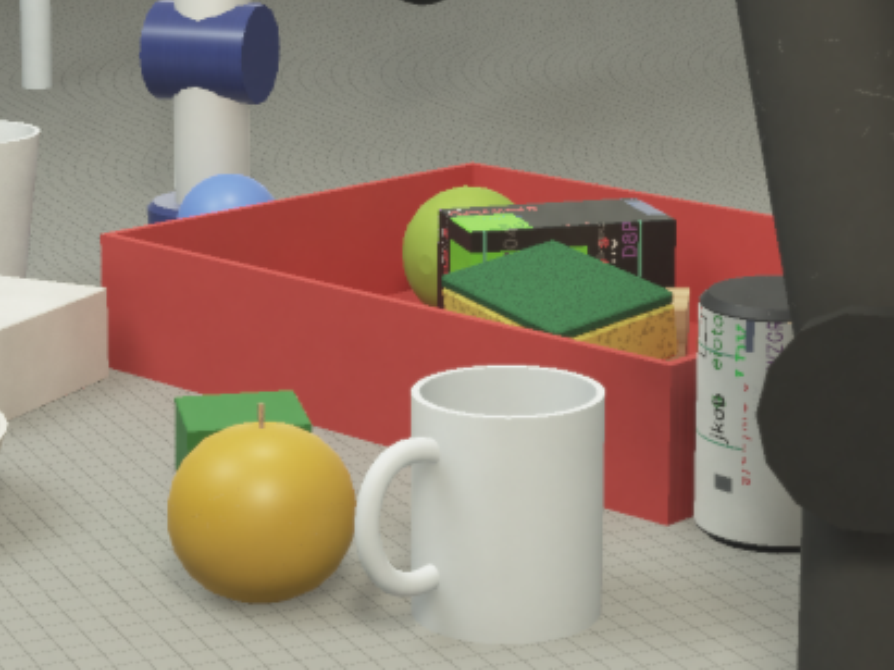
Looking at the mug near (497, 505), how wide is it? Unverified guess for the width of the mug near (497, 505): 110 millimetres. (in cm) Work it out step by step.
Distance from the camera ≈ 99.5 cm
Edge pixels: (357, 504), (601, 504)
Span in the image = 601 − 357 = 244 px
Focal length ≈ 2530 px
Actual span = distance from the camera × span in the image ÷ focal length = 99.5 × 244 ÷ 2530 = 9.6 cm
